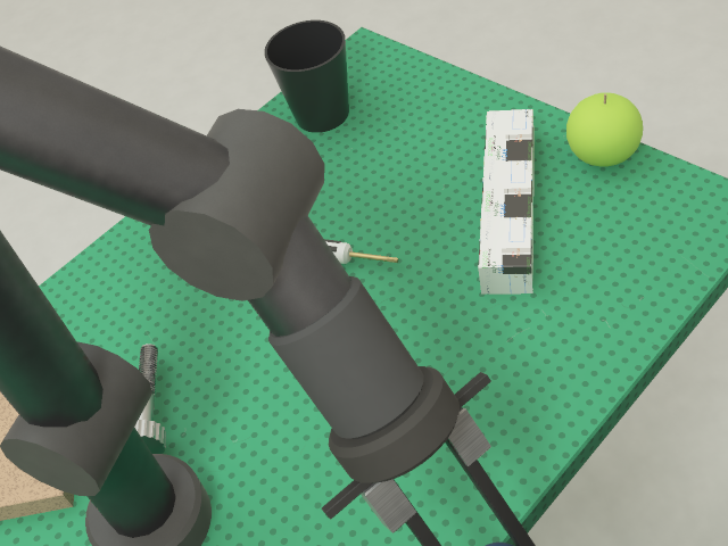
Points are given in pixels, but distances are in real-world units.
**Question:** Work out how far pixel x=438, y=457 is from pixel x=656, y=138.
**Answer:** Roughly 56.1 in.

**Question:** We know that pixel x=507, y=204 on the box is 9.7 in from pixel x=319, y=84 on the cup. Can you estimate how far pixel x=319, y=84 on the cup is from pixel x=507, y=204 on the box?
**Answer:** 9.7 in.

